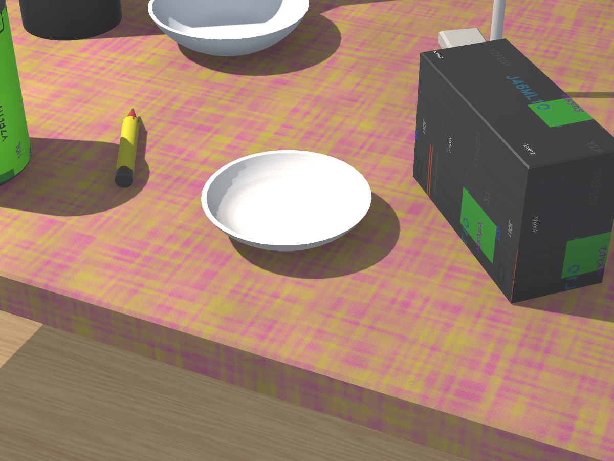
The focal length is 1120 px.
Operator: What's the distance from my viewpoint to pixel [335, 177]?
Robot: About 66.4 cm
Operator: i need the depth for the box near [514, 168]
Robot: About 55.1 cm
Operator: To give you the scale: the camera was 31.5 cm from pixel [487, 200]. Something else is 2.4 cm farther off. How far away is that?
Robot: 33.9 cm
